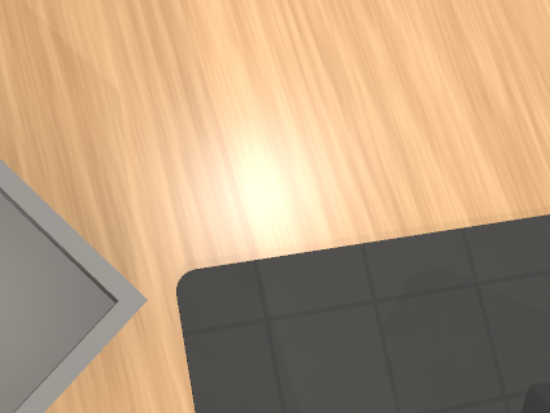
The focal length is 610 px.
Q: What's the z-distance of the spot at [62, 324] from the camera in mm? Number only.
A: 233
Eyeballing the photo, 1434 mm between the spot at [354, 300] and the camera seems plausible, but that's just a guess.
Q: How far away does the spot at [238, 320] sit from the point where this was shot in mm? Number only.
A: 255
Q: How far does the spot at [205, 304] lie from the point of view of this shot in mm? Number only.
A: 252
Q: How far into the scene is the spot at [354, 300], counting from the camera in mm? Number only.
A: 271
